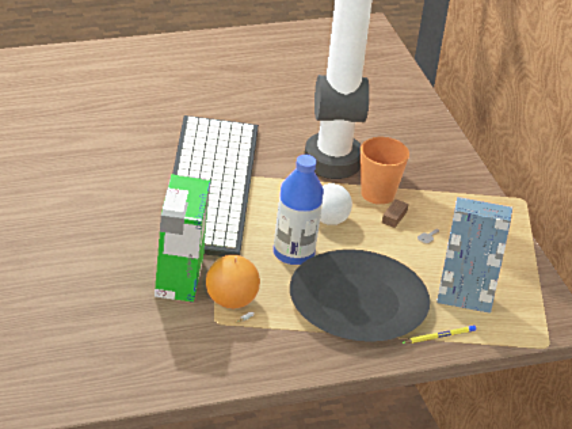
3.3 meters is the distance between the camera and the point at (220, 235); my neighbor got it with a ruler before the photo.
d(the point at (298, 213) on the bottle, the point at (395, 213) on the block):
0.24 meters
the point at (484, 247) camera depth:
3.16 meters
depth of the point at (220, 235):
3.3 meters
